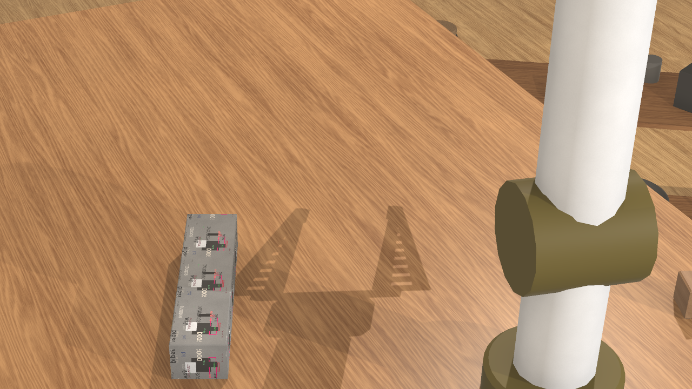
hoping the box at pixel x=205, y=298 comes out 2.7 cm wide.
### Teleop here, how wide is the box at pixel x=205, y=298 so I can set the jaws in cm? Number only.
4.9

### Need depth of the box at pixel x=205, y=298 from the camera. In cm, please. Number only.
103.8

